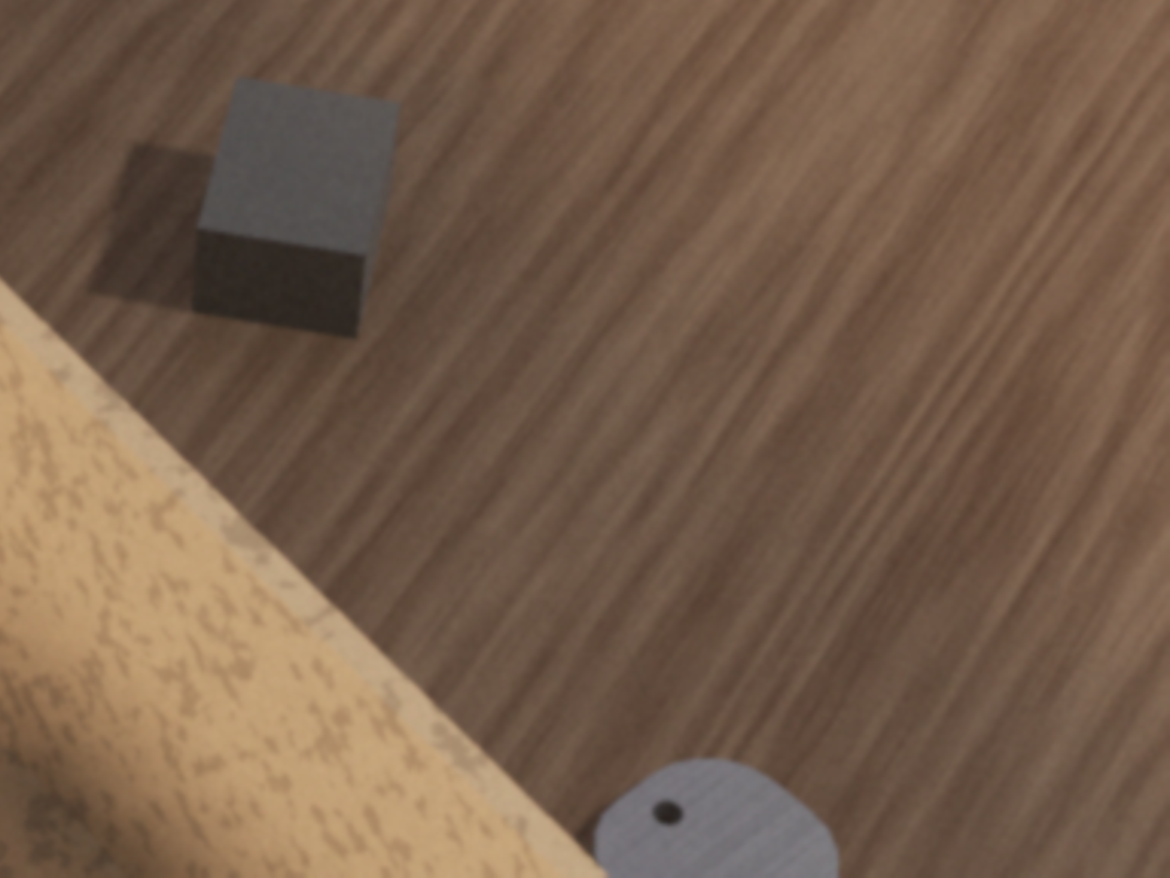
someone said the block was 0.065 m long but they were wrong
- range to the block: 0.719 m
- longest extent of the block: 0.035 m
